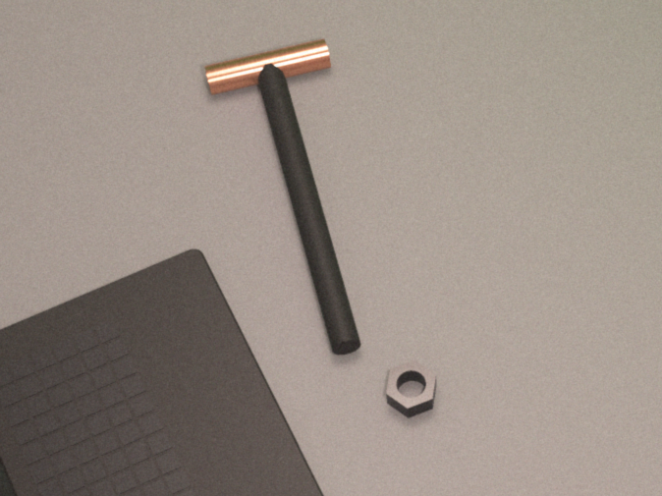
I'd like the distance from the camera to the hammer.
Around 1.66 meters.

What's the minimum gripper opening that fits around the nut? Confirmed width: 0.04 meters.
0.04 meters

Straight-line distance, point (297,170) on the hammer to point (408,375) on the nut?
0.22 meters

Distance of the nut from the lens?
1.6 meters.

